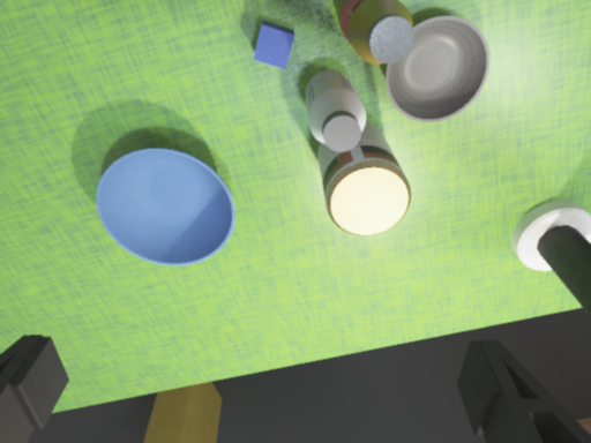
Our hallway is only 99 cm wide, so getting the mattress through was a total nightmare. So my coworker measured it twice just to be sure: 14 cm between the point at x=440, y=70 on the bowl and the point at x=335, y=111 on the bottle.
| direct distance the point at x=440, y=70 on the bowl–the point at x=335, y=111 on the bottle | 14 cm |
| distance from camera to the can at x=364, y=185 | 36 cm |
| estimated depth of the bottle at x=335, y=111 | 34 cm |
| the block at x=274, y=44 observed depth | 37 cm |
